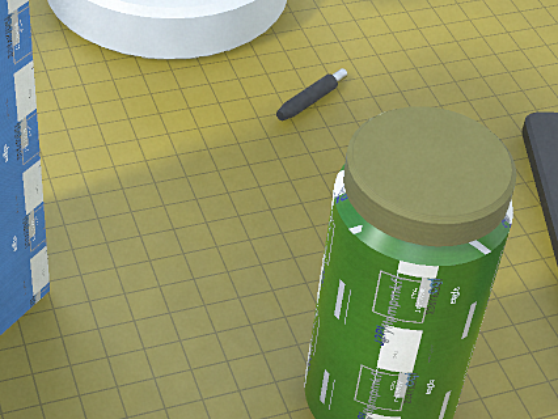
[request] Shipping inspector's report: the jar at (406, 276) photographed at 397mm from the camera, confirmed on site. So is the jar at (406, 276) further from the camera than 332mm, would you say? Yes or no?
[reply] Yes
